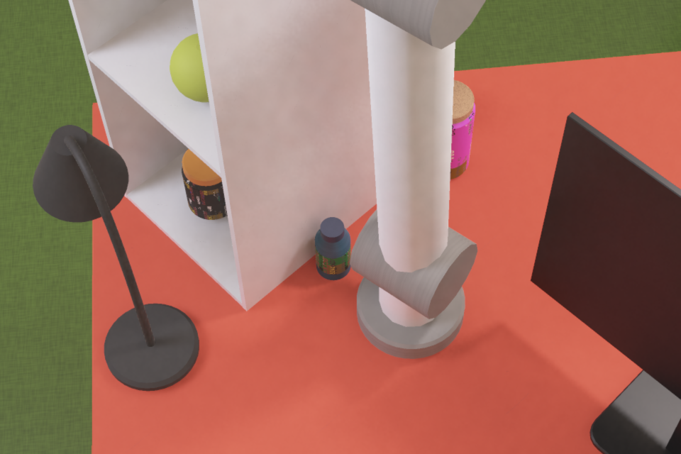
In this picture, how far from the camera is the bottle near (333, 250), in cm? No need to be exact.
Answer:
Approximately 161 cm
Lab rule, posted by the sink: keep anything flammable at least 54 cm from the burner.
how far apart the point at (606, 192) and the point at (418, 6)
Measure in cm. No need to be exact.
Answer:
Approximately 40 cm
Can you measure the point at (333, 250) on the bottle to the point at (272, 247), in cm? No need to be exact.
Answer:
Approximately 8 cm
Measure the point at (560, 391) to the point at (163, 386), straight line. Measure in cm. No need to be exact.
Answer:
Approximately 49 cm
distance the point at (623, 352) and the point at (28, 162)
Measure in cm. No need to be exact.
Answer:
Approximately 158 cm
